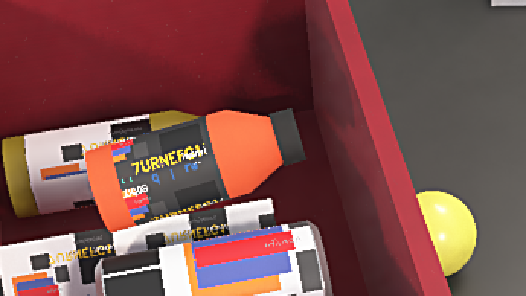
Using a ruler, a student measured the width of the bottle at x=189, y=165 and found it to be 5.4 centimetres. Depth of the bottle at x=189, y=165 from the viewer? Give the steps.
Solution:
Actual span = 5.4 cm (your figure)
Endpoints: (184, 123), (208, 205)
Span in pixels = √((208 - 184)² + (205 - 123)²) = 85 px
Focal length ≈ 1320 px
Depth = focal length · actual span / span in pixels = 1320 · 5.4 / 85 = 83.9 cm
